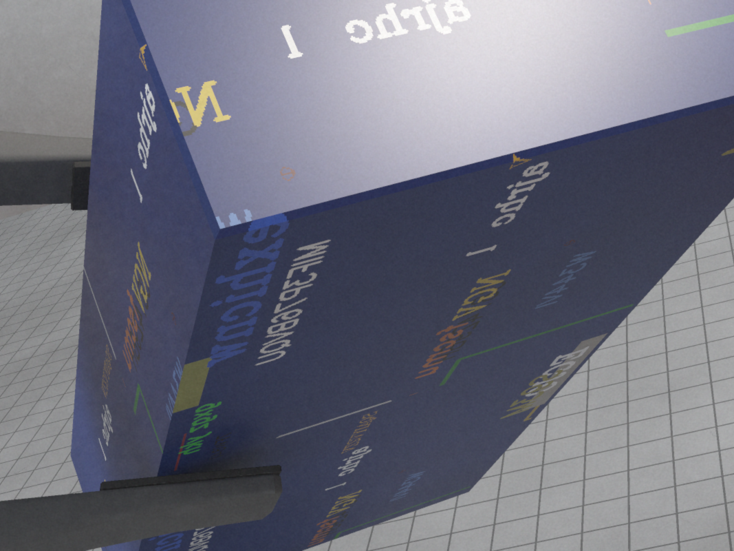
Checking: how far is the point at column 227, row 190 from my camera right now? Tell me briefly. Somewhere near 162 mm.
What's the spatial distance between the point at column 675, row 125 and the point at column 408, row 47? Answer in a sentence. They're about 37 mm apart.
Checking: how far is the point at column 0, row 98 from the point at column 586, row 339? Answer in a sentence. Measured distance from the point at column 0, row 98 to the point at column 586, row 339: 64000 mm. About 858 mm, going by the photo. Is 64000 mm a typo?
